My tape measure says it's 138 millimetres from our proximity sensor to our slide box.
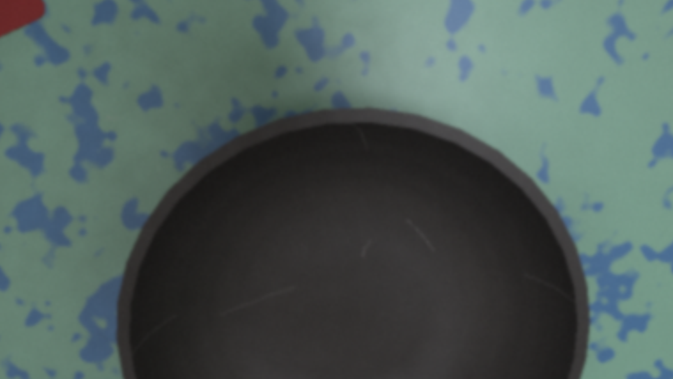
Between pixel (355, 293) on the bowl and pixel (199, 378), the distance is 48 millimetres.
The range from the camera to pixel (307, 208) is 144 millimetres.
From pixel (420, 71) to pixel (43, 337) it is 129 millimetres.
